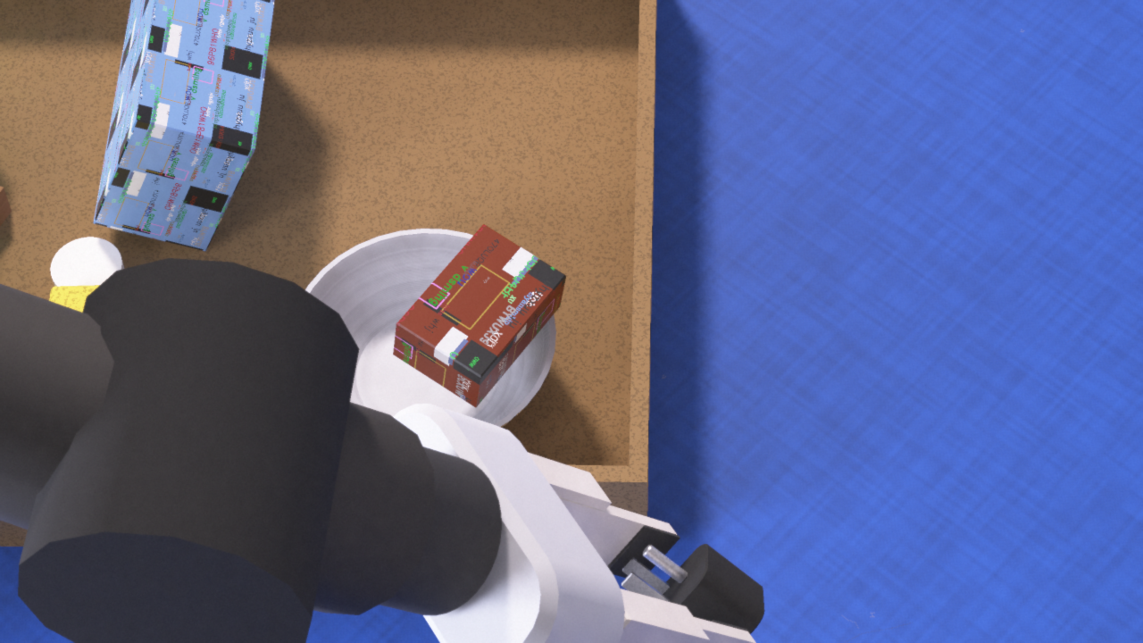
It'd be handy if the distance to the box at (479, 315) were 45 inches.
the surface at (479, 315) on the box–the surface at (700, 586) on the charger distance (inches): 15.9
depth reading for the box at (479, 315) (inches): 50.6
